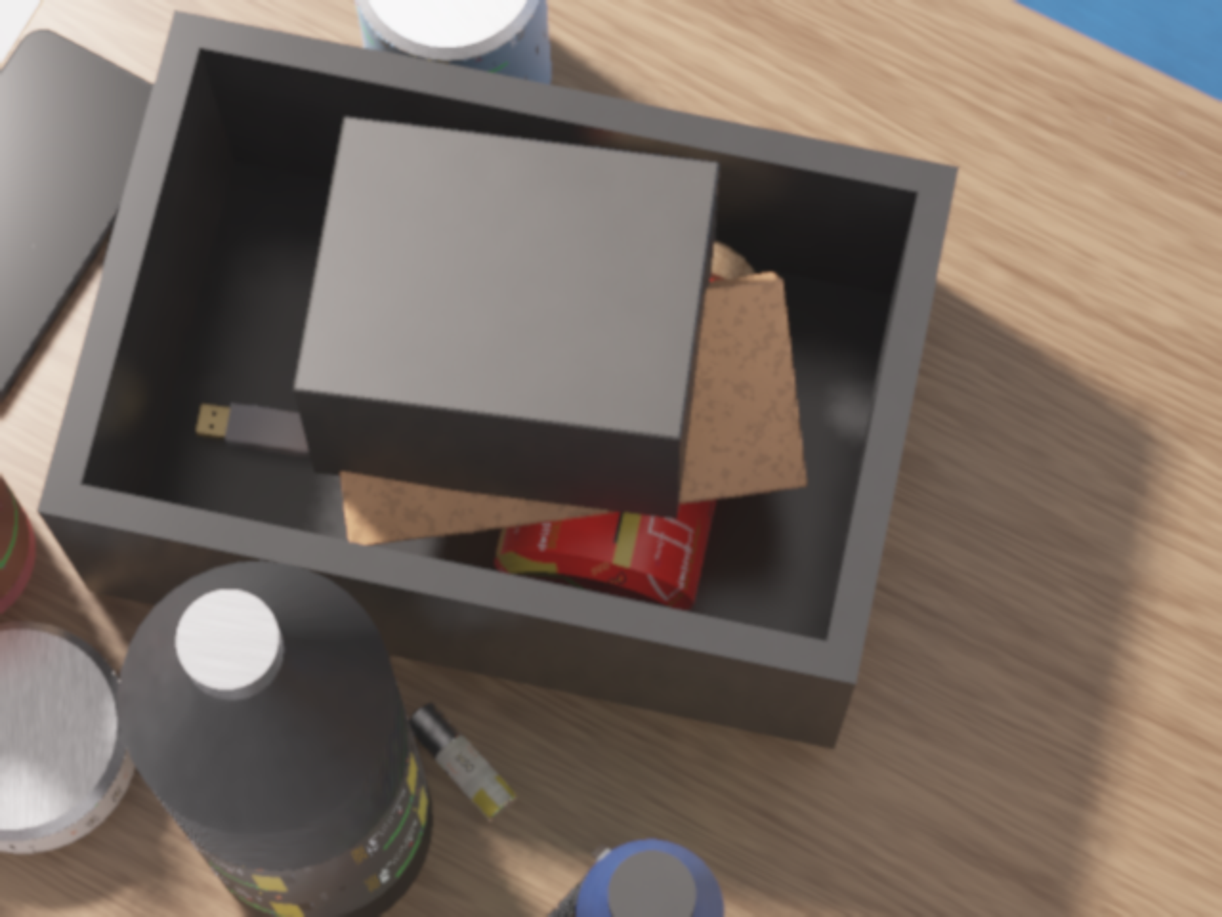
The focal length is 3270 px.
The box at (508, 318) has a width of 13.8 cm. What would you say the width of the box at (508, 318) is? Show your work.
True span = 13.8 cm, as given
No estimate is needed, so the answer is 13.8 cm.
